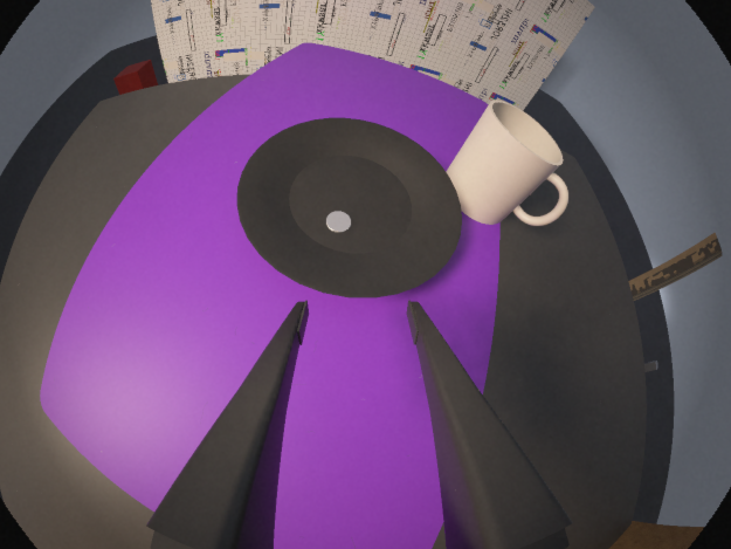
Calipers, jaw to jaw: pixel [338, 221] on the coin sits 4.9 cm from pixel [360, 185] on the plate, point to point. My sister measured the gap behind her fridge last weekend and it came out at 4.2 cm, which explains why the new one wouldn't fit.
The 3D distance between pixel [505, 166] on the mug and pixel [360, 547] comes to 32.8 cm.
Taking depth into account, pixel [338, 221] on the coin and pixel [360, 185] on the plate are 4.9 cm apart.
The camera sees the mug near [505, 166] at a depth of 19 cm.
